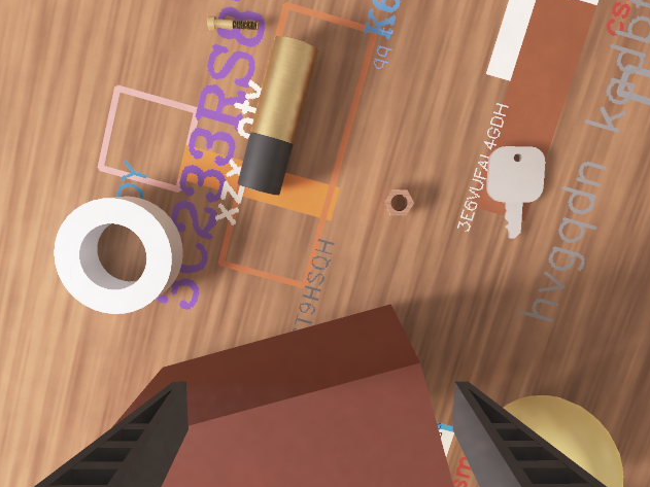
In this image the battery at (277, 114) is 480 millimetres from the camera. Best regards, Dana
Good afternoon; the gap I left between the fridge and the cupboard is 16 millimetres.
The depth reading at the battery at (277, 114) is 480 millimetres.
